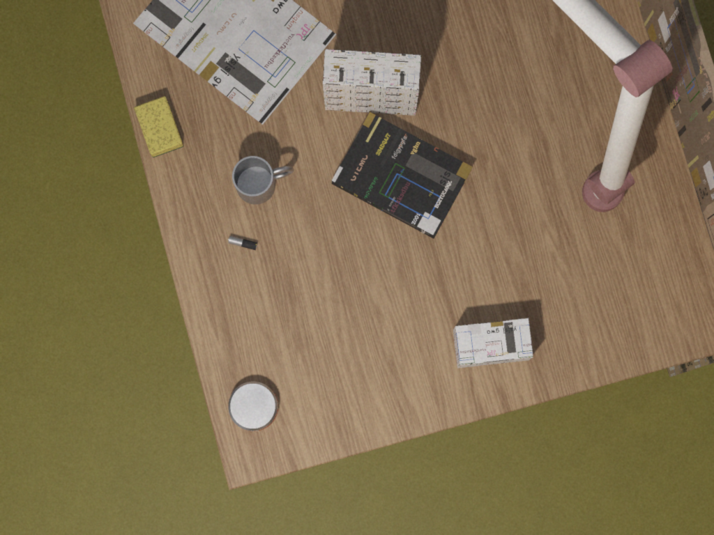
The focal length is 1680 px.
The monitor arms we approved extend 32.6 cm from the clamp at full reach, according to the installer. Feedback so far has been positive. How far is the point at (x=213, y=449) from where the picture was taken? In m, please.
3.63 m

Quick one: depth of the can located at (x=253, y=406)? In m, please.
2.88 m

